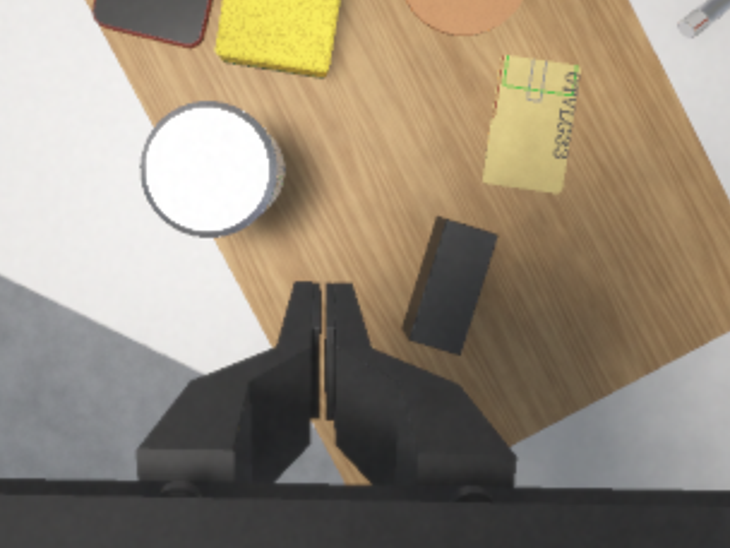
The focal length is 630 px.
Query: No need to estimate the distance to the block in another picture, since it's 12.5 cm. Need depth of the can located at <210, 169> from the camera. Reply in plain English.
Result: The can located at <210, 169> sits 29 cm from the camera.
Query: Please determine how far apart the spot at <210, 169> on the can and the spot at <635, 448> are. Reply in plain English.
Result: A string stretched from the spot at <210, 169> on the can to the spot at <635, 448> would measure 35.2 cm.
